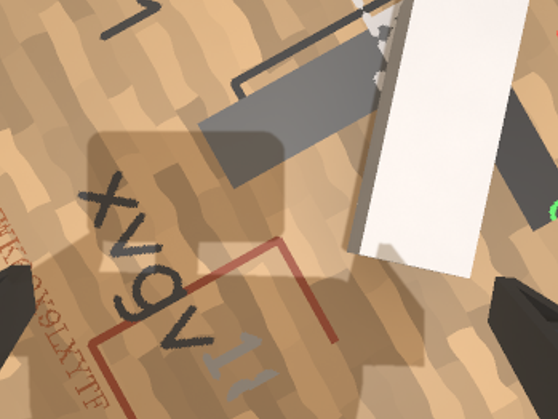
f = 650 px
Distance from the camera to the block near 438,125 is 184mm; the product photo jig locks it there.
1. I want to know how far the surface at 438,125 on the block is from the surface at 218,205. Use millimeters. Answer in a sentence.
It comes to 72mm.
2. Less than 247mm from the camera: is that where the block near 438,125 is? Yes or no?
Yes.
